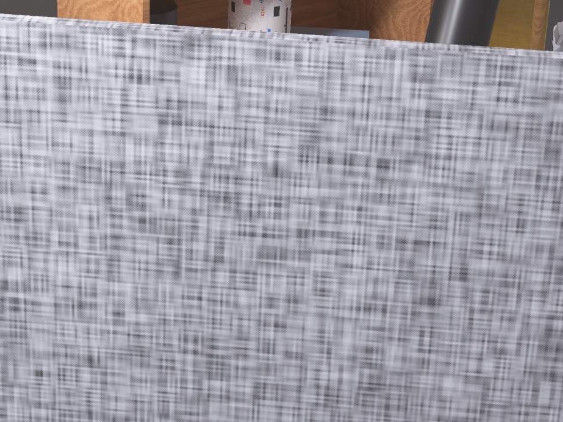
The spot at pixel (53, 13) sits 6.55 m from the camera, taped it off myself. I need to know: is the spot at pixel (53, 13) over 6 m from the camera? yes
